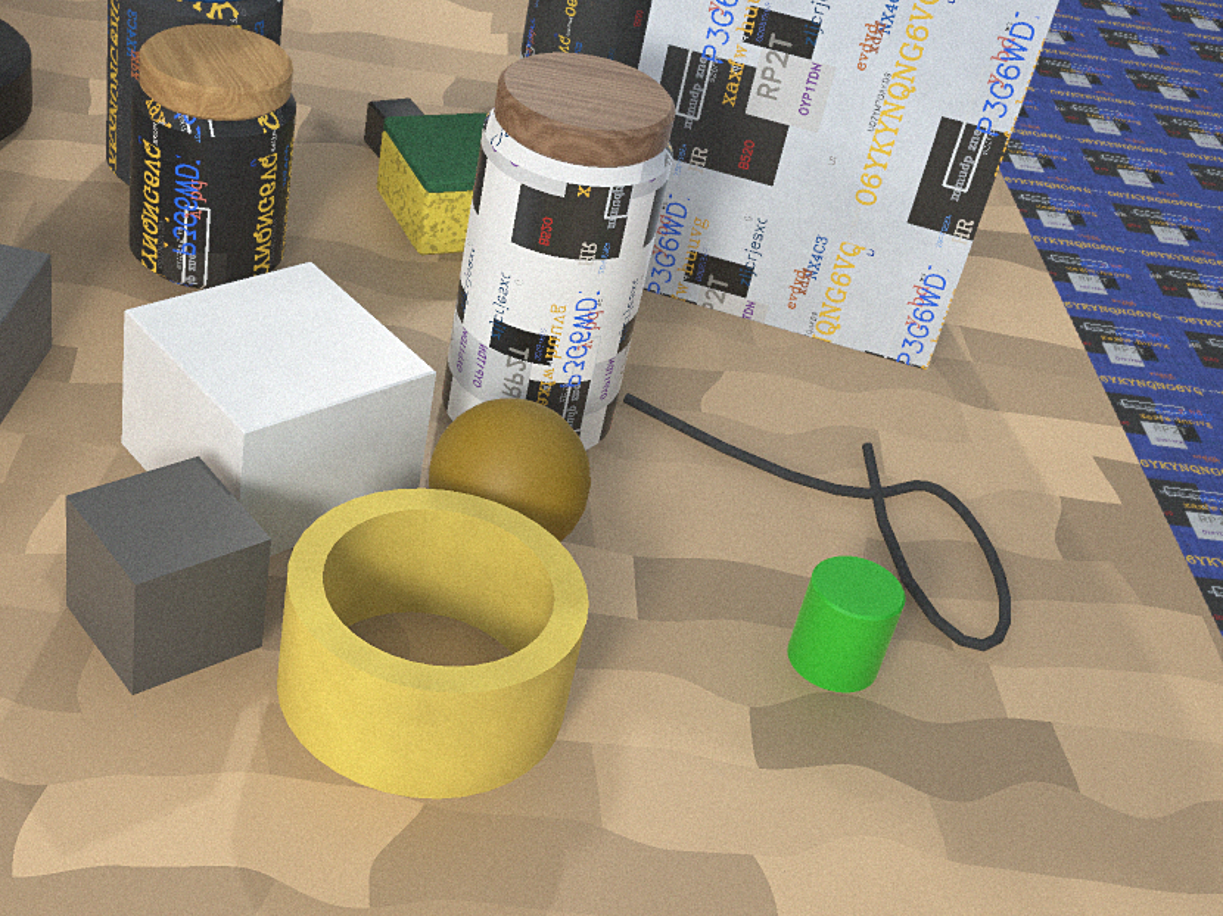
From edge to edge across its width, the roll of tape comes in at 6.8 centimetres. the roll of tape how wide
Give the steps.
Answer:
Physical size = 6.8 cm (your figure)
Answer: 6.8 cm
